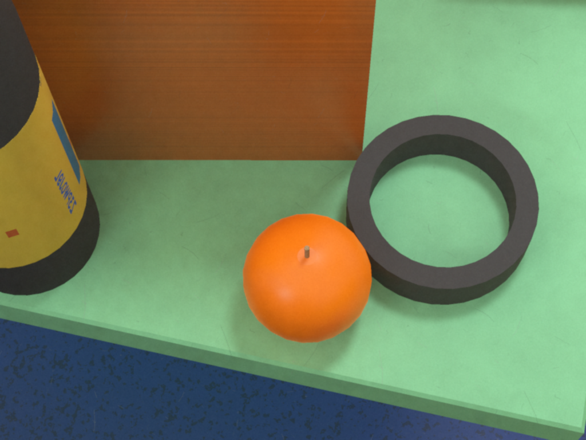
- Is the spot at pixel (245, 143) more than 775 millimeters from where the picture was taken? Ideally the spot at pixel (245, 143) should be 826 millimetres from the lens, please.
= No.
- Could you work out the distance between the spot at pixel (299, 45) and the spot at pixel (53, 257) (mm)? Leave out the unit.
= 165
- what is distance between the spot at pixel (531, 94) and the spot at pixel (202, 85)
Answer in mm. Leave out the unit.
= 199
